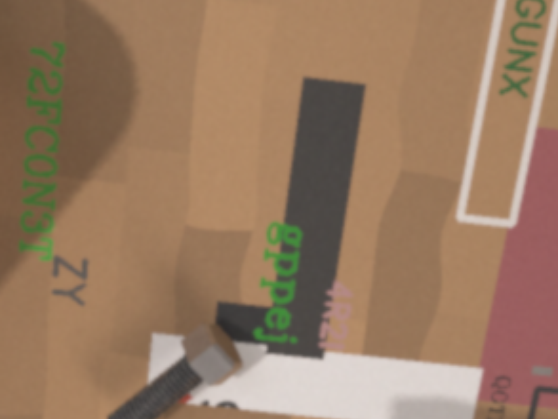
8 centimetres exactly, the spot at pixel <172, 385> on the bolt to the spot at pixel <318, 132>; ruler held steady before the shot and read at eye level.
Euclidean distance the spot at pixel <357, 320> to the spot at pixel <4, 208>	10 centimetres
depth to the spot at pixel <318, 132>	20 centimetres
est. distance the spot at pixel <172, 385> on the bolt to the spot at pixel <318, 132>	8 centimetres
